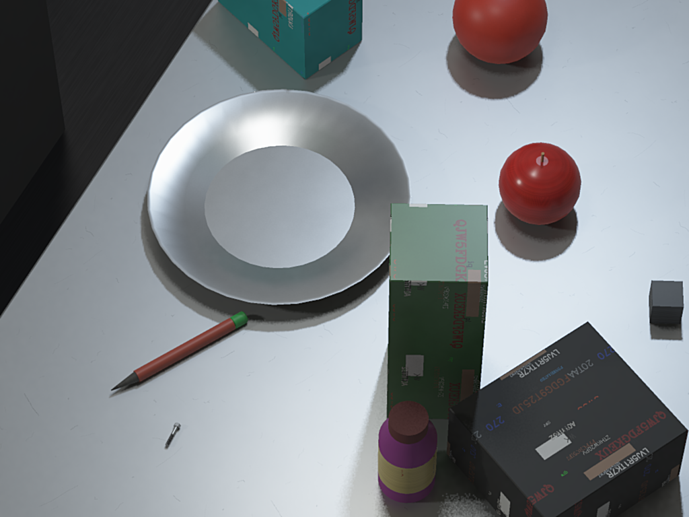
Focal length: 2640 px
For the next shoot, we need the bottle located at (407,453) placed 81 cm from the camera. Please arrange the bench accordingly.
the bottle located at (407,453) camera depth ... 197 cm
